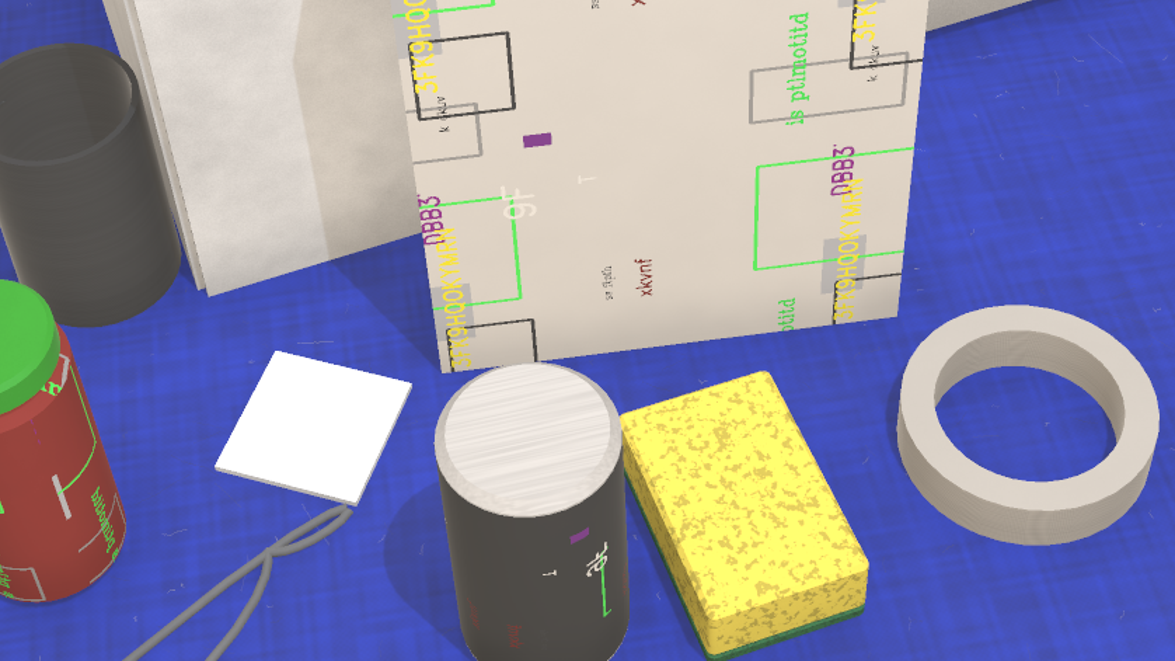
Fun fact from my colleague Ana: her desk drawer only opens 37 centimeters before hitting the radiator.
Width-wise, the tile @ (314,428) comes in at 6.3 centimeters.
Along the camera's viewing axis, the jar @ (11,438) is 78.9 centimeters out.
